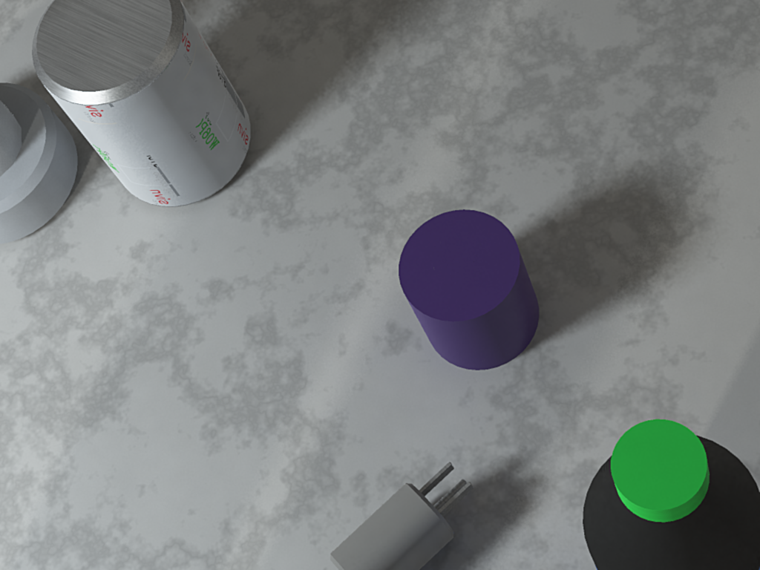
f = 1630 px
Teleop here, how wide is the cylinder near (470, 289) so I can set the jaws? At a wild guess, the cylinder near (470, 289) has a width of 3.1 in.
Maybe 2 in.
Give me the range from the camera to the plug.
It's roughly 27.1 in from the lens.
